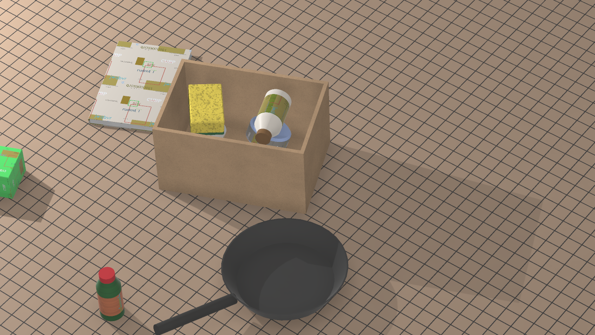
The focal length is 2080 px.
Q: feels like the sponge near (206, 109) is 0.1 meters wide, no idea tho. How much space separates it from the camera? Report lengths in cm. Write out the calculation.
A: Real size ≈ 6.6 cm
Opposite edges: (189, 110), (223, 108)
Size in the image = sqrt((223 - 189)^2 + (110 - 108)^2) = 34 px
Distance = focal length * real size / size in the image = 2080 * 6.6 / 34 = 403.8 cm
